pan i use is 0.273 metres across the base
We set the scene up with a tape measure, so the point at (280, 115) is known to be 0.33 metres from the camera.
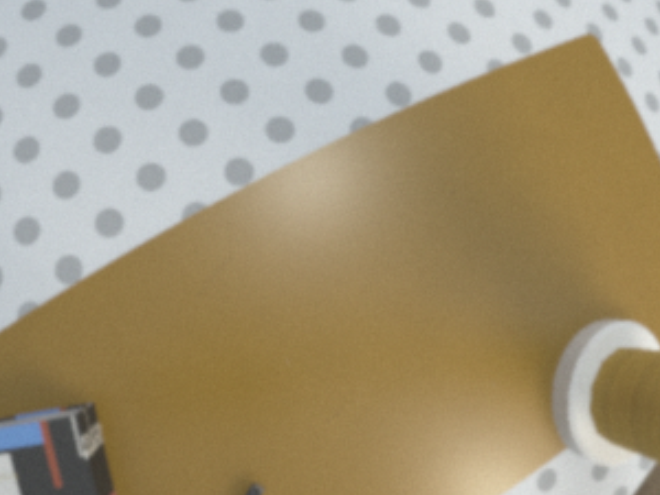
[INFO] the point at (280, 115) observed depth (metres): 0.33
